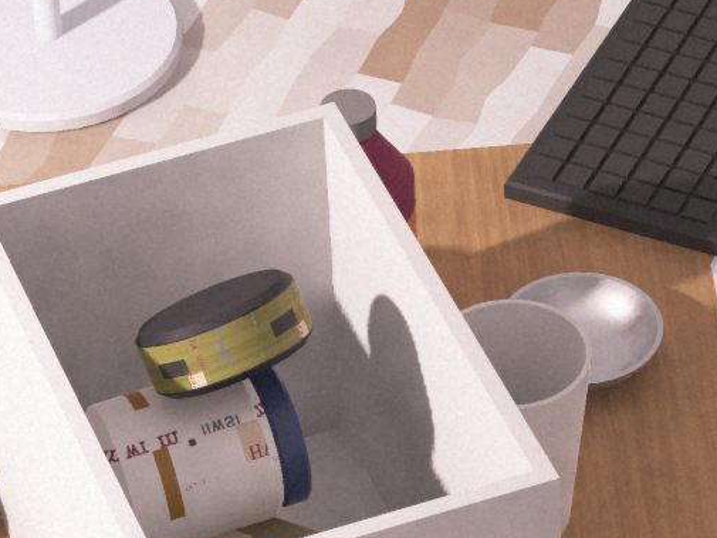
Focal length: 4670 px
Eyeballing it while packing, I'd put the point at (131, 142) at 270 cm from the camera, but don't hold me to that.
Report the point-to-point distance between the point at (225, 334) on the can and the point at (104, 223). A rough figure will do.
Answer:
12 cm
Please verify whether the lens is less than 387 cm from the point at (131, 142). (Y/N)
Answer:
Y
